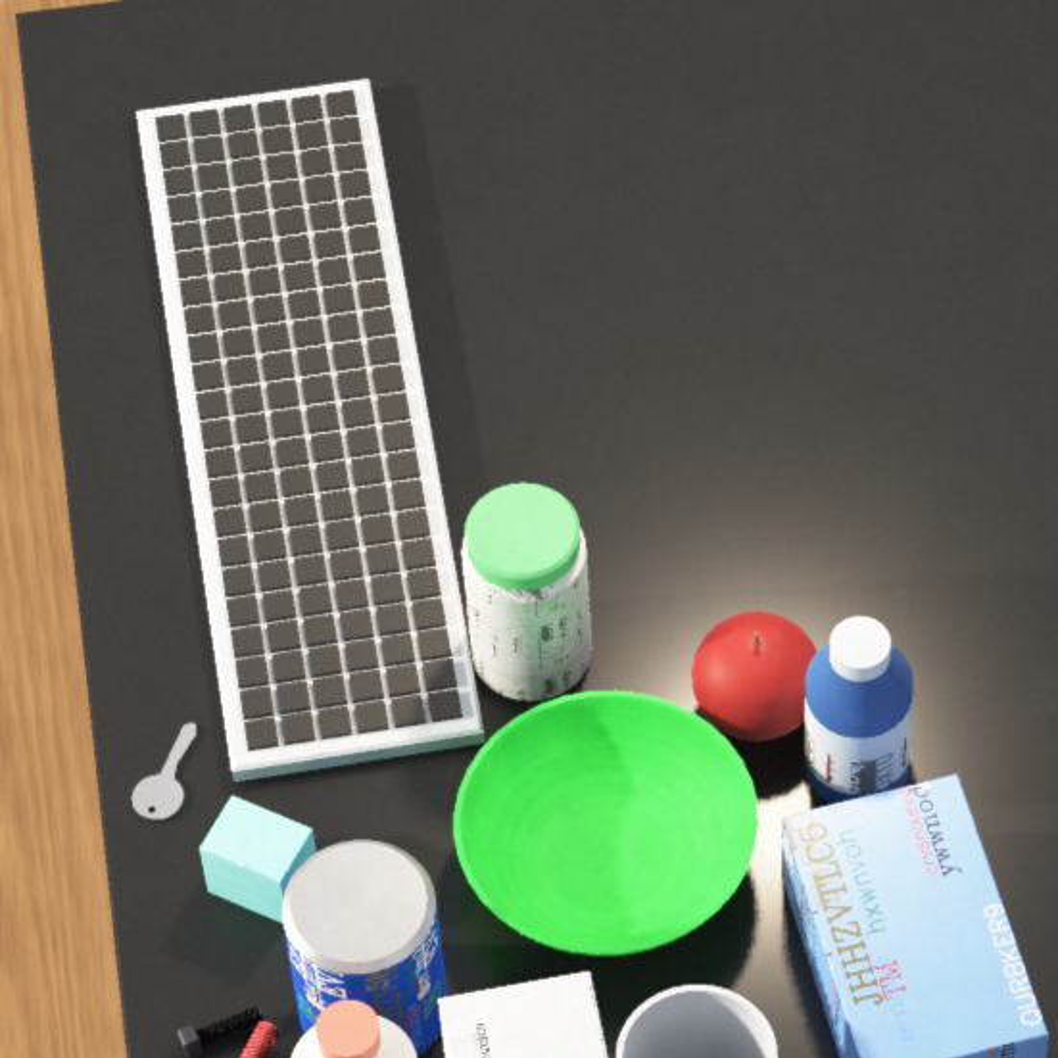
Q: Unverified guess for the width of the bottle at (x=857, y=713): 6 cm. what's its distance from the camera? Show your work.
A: Physical span ≈ 5.3 cm
Endpoints: (805, 710), (911, 710)
Apparent span = 911 − 805 = 106 px
Focal length ≈ 5090 px
Depth = focal length × physical span / apparent span = 5090 × 5.3 / 106 = 254.5 cm
